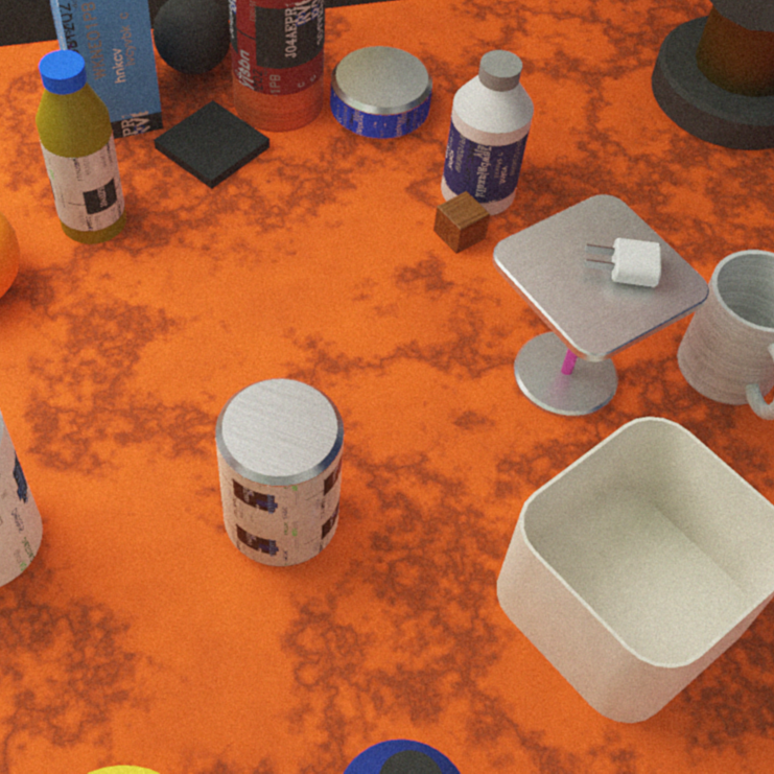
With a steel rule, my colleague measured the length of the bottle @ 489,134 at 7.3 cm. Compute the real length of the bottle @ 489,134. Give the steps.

Physical size ≈ 7.3 cm (from the question)
No estimate is needed, so the answer is 7.3 cm.
